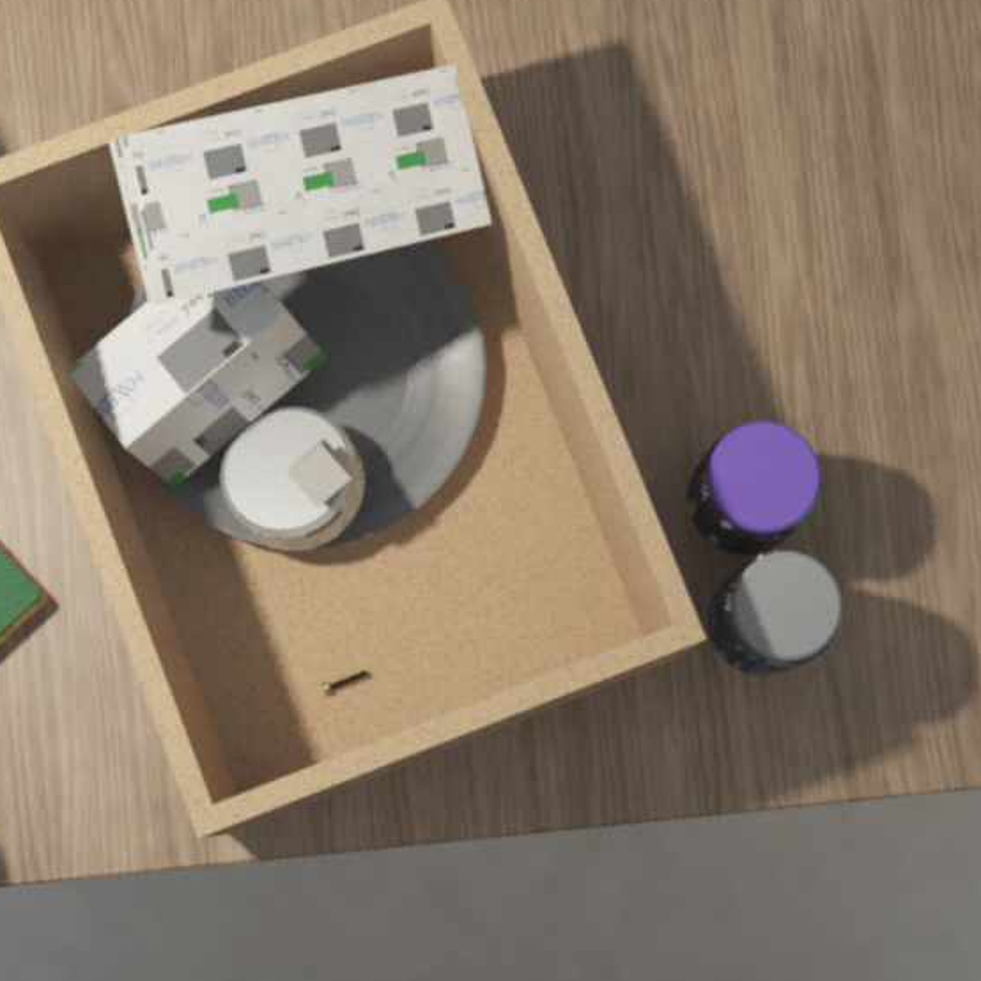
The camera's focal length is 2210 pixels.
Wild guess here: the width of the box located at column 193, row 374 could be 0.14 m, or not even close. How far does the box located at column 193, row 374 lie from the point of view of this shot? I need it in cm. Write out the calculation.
Physical span ~ 12.4 cm
Opposite edges: (115, 433), (275, 296)
Span in pixels = sqrt((275 - 115)**2 + (433 - 296)**2) = 211 px
Distance = focal length * physical span / span in pixels = 2210 * 12.4 / 211 = 129.9 cm
